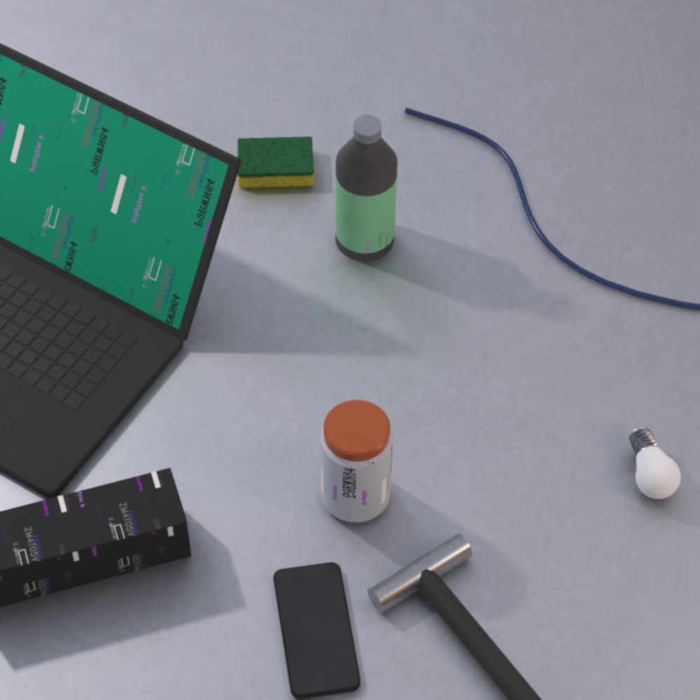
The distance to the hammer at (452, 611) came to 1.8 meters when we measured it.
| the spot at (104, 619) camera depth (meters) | 1.82 |
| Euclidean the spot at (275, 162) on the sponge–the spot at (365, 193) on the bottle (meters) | 0.19 |
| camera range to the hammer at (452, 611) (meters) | 1.8 |
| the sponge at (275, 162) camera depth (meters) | 2.14 |
